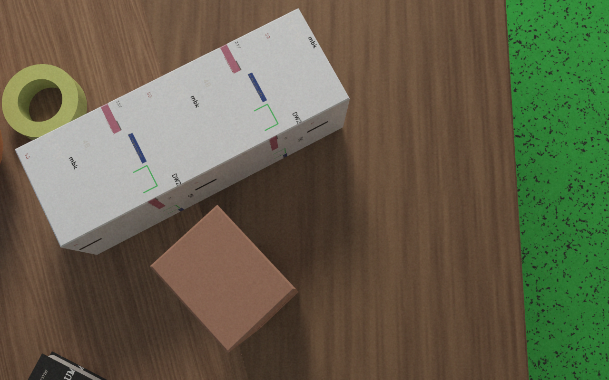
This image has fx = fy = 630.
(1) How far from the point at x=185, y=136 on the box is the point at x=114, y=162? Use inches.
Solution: 1.8in
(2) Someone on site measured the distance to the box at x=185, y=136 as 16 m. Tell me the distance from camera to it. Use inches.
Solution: 16 m can't be right. It looks like about 15.6in.
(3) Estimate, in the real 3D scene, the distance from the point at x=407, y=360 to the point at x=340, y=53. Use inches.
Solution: 9.1in
